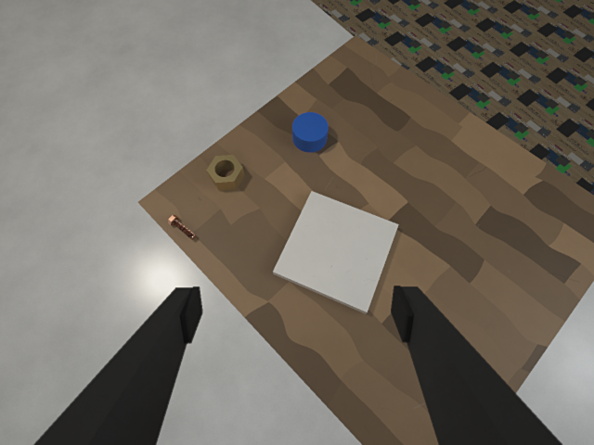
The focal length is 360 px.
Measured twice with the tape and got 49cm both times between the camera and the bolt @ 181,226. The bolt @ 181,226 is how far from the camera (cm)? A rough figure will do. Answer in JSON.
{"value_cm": 49}

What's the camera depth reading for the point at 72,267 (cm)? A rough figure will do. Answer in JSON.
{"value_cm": 48}

